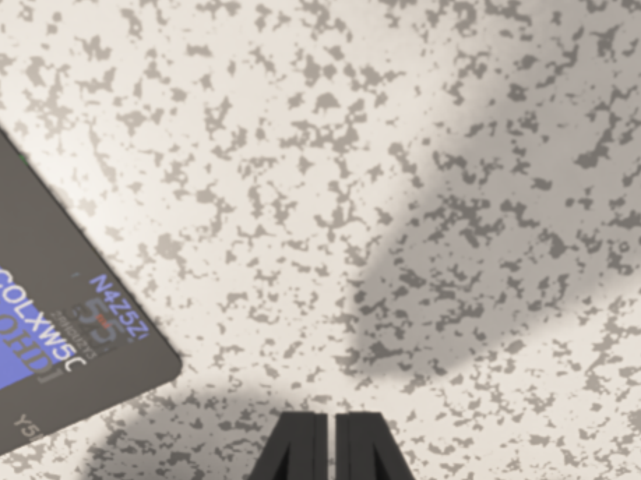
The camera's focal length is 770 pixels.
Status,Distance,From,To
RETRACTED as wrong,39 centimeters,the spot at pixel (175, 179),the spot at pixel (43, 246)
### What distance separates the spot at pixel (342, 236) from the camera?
Approximately 11 centimeters

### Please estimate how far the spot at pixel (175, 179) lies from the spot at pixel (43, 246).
Approximately 2.2 centimeters

